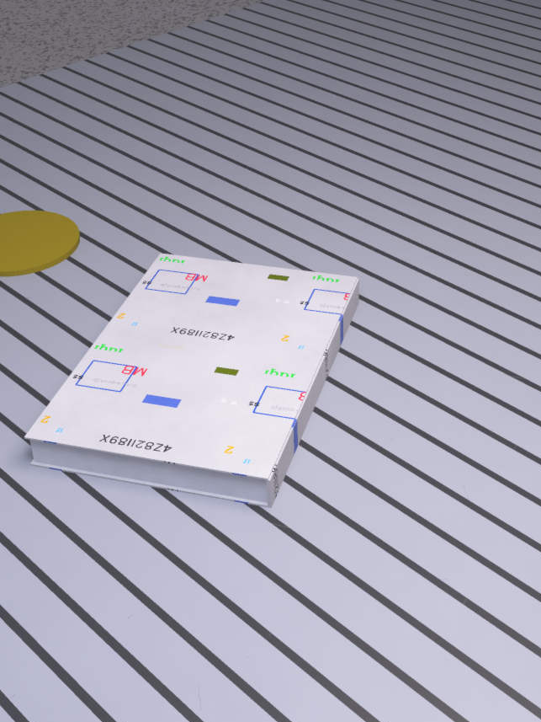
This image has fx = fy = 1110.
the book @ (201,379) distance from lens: 603 millimetres
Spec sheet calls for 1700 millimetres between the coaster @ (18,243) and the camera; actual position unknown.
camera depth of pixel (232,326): 644 millimetres
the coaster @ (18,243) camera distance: 764 millimetres
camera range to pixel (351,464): 570 millimetres
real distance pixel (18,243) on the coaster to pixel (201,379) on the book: 230 millimetres
